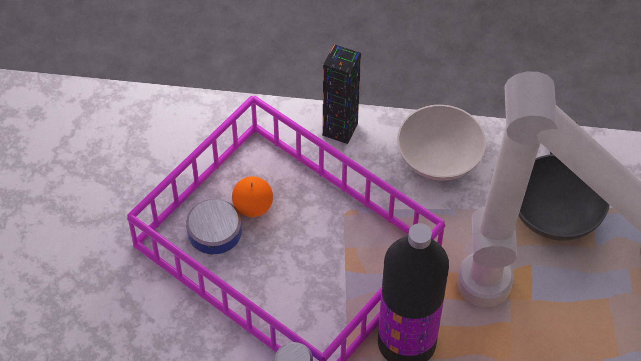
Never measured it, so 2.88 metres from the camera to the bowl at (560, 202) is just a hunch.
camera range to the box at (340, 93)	2.16 metres
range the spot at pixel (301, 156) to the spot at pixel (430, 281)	0.46 metres
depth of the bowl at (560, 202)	2.21 metres
